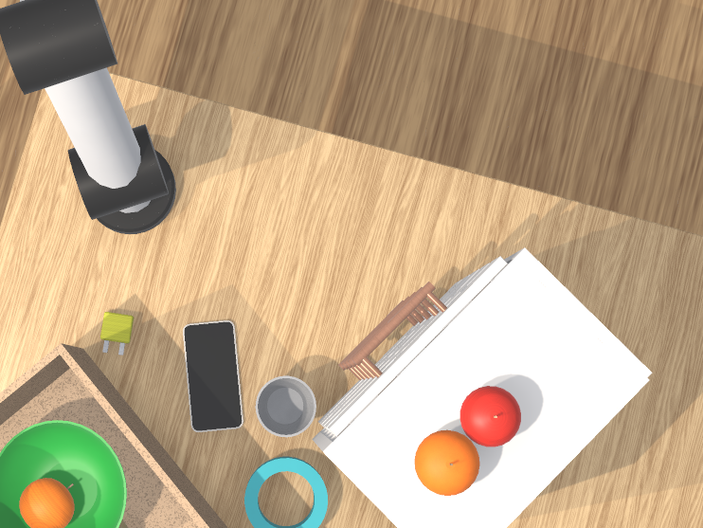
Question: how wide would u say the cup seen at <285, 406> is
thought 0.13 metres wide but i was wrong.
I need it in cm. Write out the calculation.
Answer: Distance from the camera ≈ 199.6 cm
Opposite edges: (256, 406), (315, 406)
Apparent size = 315 − 256 = 59 px
Focal length ≈ 1500 px
Real size = distance from the camera × apparent size / focal length = 199.6 × 59 / 1500 = 7.9 cm
